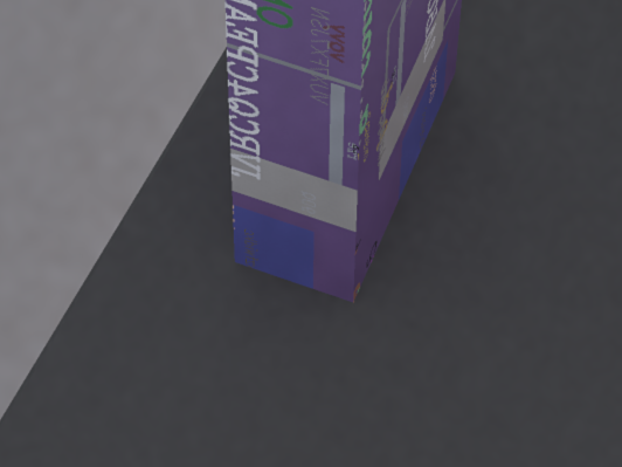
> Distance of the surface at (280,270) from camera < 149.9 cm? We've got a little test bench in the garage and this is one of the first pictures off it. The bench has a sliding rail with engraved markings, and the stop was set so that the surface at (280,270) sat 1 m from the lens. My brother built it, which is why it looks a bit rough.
Yes.
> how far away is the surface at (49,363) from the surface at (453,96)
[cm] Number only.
19.9
